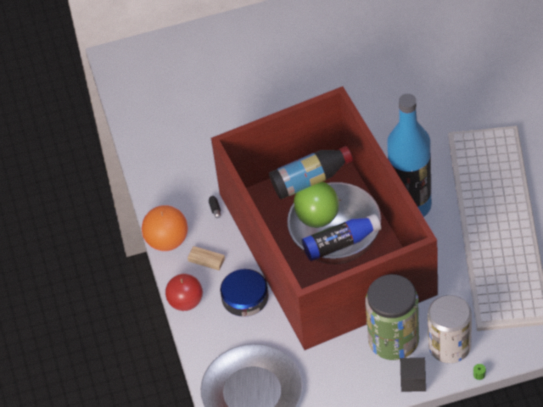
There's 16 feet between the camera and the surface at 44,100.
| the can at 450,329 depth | 11.4 feet |
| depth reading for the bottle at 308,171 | 11.9 feet |
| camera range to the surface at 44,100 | 16 feet |
